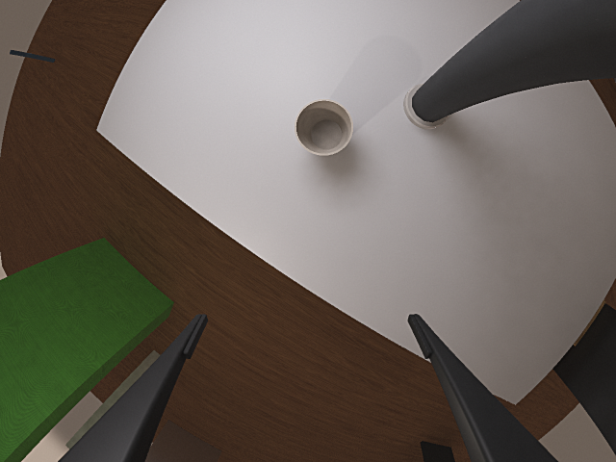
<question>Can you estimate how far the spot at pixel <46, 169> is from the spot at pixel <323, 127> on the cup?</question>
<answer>2745 millimeters</answer>
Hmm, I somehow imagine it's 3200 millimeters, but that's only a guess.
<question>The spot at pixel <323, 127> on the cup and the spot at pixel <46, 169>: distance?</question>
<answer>2745 millimeters</answer>
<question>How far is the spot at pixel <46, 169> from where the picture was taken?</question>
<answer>1409 millimeters</answer>
